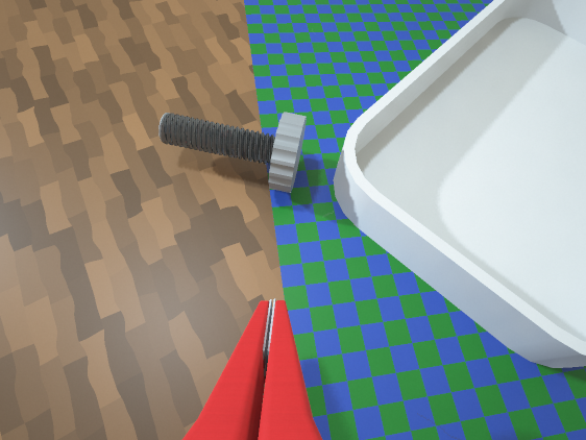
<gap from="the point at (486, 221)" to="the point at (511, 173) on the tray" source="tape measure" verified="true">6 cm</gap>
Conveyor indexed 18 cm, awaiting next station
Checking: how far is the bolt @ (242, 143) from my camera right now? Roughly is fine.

Approximately 25 cm.

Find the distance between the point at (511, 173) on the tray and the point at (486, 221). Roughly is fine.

6 cm.

